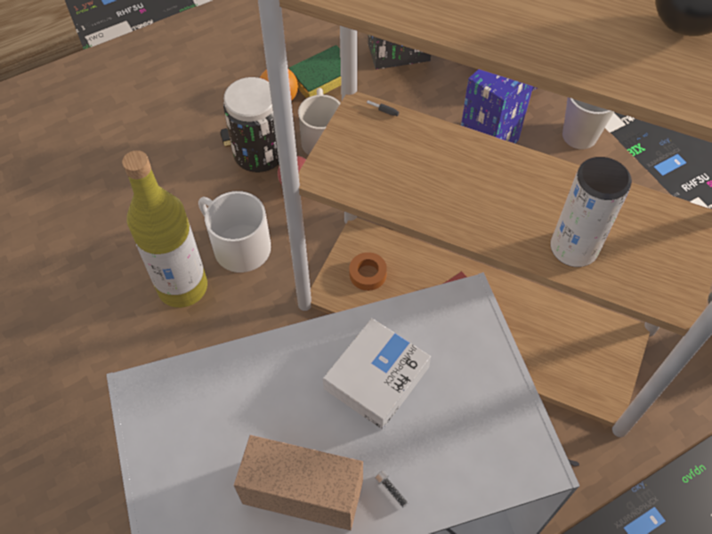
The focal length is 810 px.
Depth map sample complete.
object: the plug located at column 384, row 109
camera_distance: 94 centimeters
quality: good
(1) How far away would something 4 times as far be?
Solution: 376 centimeters.
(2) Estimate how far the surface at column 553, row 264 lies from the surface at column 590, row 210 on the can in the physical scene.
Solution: 10.3 centimeters.
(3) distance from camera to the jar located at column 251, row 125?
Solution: 115.3 centimeters.
